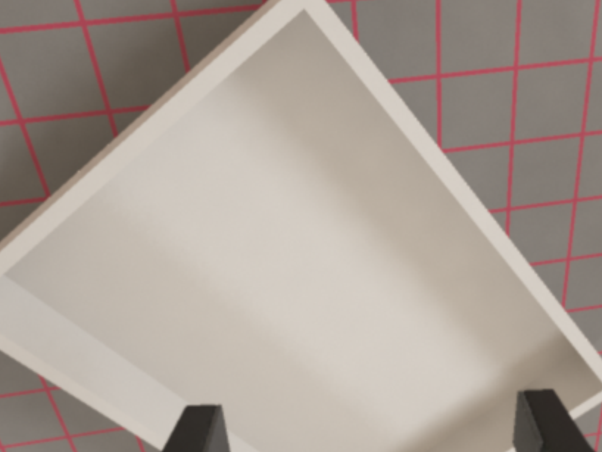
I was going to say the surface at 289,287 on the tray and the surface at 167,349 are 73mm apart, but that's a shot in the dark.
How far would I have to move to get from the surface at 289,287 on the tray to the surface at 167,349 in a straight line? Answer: about 58mm
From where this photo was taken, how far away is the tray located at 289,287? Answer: about 232mm
